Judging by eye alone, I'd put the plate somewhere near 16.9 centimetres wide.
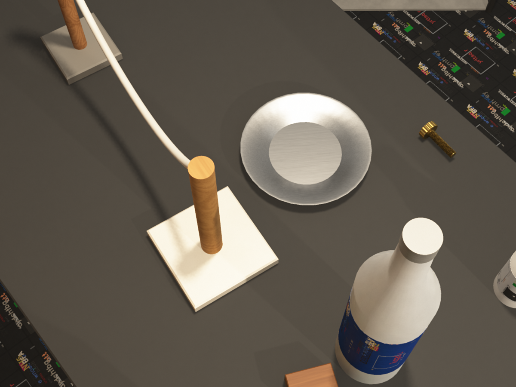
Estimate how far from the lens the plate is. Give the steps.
True span ≈ 16.0 cm
Edges: (240, 148), (371, 148)
Span in the image = 371 - 240 = 131 px
Focal length ≈ 750 px
Distance = focal length * true span / span in the image = 750 * 16.0 / 131 = 91.6 cm
